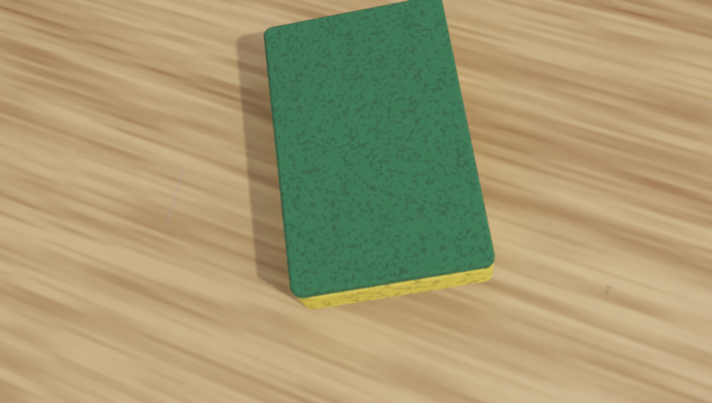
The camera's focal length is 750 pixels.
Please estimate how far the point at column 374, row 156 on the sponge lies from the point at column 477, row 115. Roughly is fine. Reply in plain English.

About 0.05 m, straight-line.

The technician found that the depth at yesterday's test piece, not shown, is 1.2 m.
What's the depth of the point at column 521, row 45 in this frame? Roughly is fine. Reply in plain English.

Depth: 0.28 m.

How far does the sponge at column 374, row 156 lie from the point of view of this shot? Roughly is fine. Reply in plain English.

Somewhere near 0.25 m.

